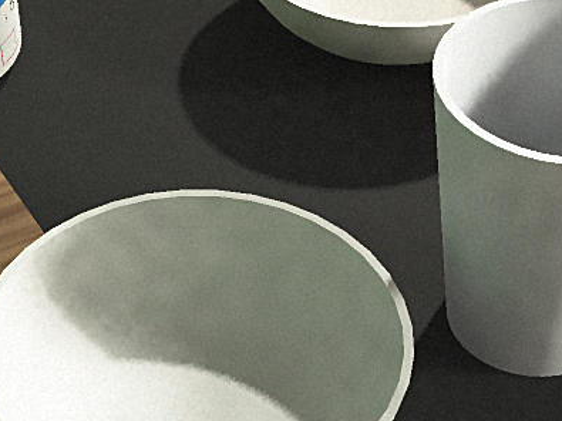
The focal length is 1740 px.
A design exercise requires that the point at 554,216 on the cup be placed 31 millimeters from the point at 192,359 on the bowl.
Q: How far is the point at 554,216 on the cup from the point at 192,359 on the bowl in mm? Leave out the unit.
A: 134
